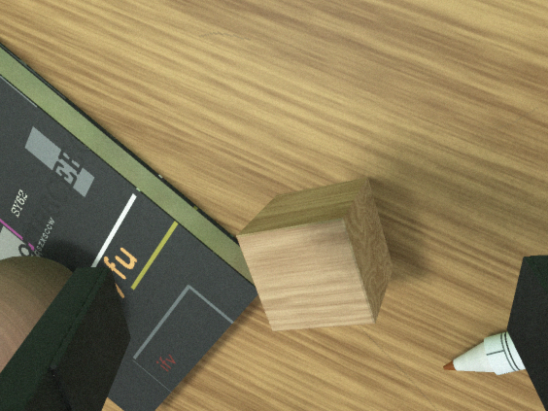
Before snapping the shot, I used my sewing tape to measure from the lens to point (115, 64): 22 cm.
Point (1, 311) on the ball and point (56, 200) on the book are 5.5 cm apart.
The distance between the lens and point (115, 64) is 22 cm.
